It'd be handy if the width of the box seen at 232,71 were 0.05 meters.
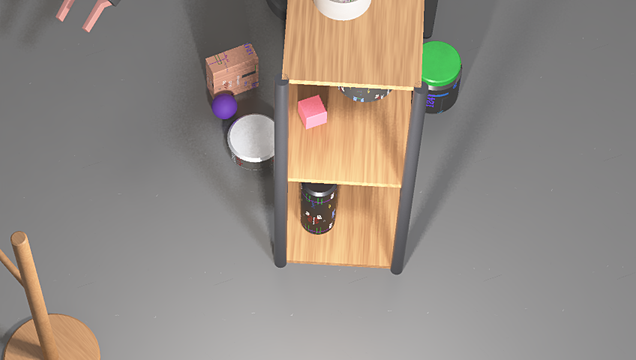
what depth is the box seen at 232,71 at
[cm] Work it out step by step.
Actual span: about 8.3 cm
Endpoints: (207, 81), (257, 63)
Span in pixels = sqrt((257 - 207)^2 + (81 - 63)^2) = 53 px
Focal length: about 1880 px
Distance from the camera = focal length * actual span / span in pixels = 1880 * 8.3 / 53 = 294.4 cm
